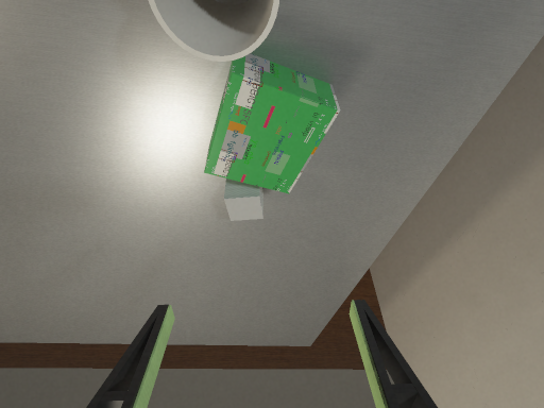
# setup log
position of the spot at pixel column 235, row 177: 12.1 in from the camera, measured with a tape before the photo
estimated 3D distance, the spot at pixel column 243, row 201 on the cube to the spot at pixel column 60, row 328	29.5 in
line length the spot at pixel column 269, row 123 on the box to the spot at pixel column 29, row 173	12.4 in
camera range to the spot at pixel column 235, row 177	12.1 in
